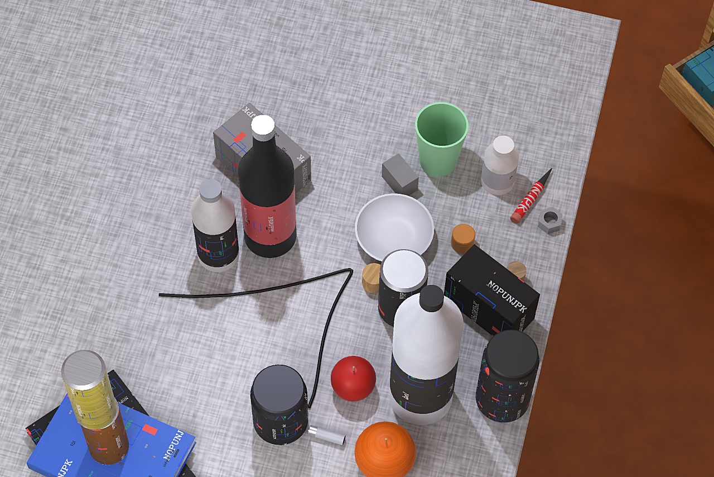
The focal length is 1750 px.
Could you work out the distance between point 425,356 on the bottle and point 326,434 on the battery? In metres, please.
0.25 metres
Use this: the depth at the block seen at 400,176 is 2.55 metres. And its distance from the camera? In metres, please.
2.55 metres
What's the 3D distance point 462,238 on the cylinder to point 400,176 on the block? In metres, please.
0.13 metres
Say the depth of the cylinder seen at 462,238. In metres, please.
2.51 metres
